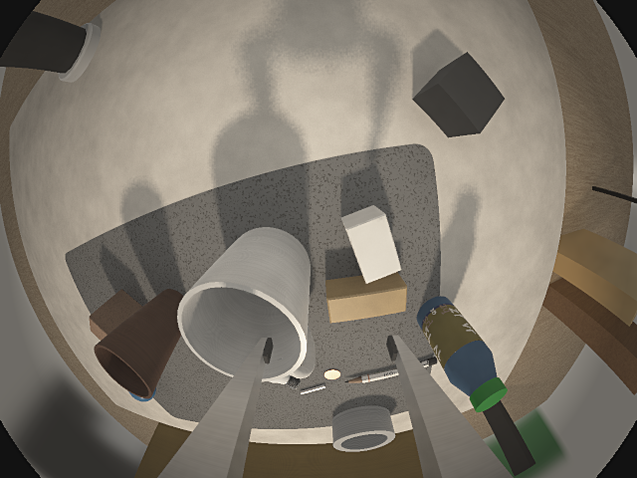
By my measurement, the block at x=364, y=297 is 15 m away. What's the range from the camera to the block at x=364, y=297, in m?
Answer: Roughly 0.179 m. The 15 m figure must have the wrong number or unit.
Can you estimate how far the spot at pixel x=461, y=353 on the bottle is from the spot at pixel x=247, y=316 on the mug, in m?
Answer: Around 0.186 m, point to point.
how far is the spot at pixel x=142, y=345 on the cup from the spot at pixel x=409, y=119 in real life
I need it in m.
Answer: I get 0.293 m.
